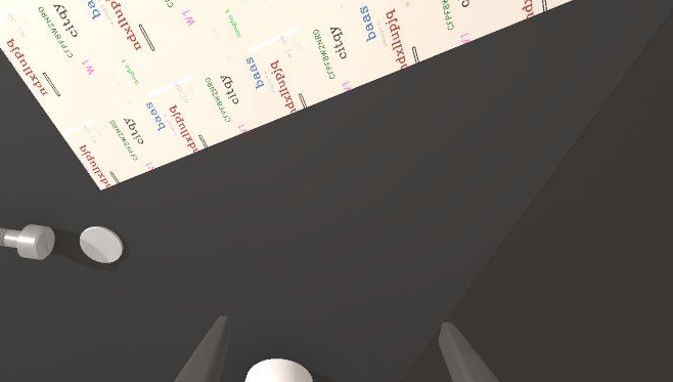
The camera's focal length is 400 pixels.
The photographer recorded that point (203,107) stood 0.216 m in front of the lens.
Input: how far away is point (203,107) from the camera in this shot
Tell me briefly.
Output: From what you told me, 0.216 m.
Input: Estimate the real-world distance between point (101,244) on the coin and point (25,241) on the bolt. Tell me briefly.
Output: Straight line: 0.042 m.
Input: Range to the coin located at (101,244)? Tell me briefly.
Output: 0.249 m.
